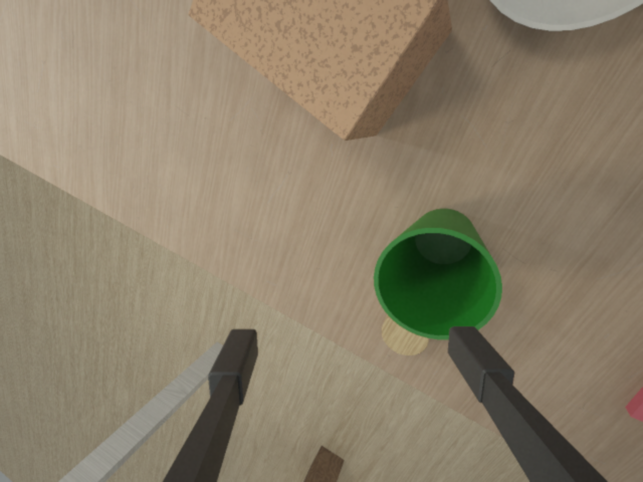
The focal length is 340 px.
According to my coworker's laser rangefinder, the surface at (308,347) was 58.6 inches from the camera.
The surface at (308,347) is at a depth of 58.6 inches.
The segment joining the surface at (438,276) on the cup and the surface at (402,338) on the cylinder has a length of 2.8 inches.
